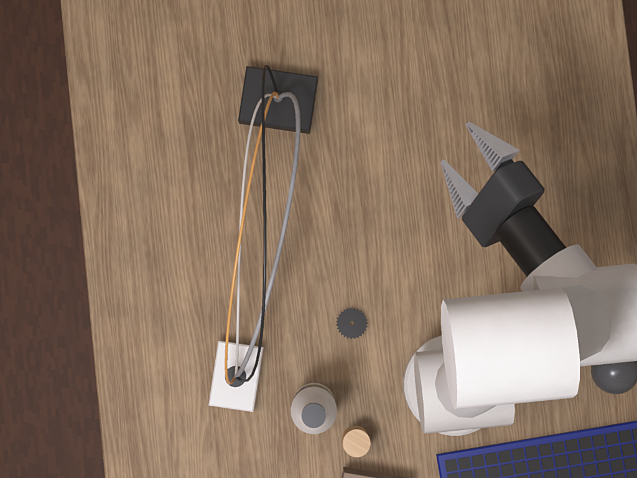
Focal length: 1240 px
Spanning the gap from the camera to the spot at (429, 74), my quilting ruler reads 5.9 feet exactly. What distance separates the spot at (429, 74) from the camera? 5.9 feet.
